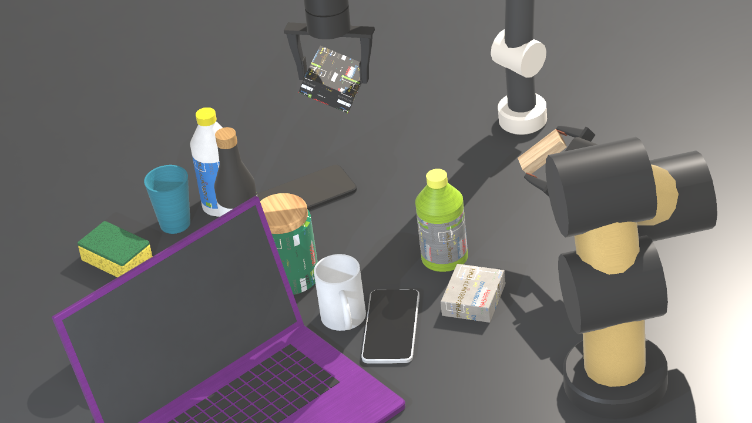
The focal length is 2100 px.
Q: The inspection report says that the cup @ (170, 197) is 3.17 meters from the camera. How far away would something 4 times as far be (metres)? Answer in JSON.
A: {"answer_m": 12.68}
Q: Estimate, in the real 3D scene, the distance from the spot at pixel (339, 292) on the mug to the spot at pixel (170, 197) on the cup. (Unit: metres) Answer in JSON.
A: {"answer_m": 0.36}
